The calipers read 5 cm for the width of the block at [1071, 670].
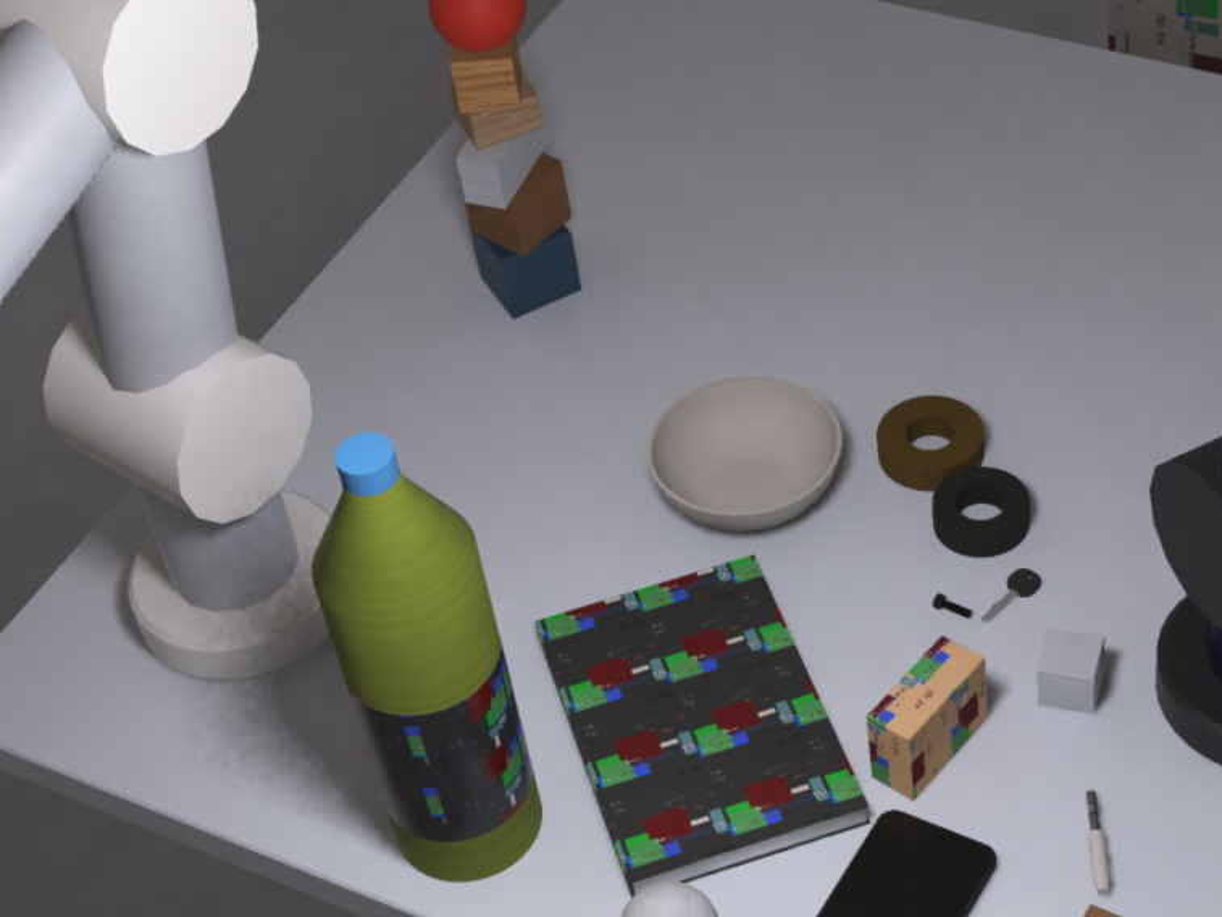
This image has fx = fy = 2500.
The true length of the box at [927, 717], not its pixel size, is 13 cm.
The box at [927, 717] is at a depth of 190 cm.
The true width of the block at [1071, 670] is 5 cm.
